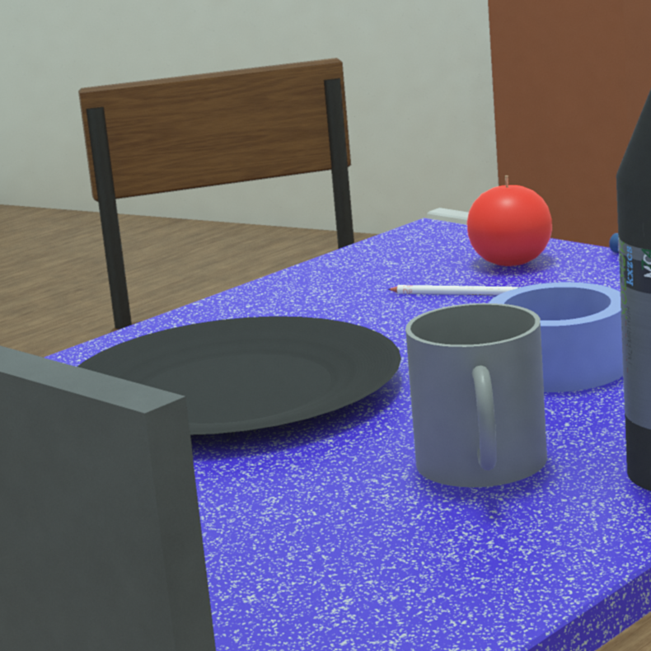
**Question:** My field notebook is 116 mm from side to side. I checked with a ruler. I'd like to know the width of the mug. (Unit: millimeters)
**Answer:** 81 mm

